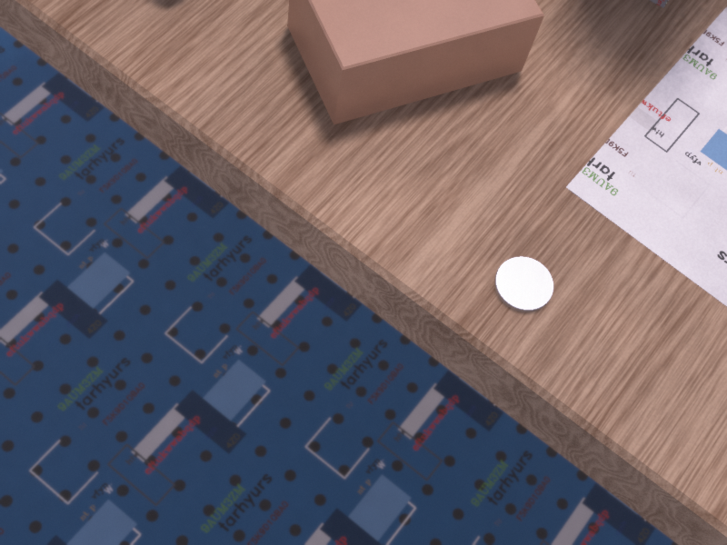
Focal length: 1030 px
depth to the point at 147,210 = 47.5 inches
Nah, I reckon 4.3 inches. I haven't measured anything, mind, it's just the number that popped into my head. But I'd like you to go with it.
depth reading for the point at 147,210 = 47.5 inches
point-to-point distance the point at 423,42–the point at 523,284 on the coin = 3.2 inches
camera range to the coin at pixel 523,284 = 12.7 inches
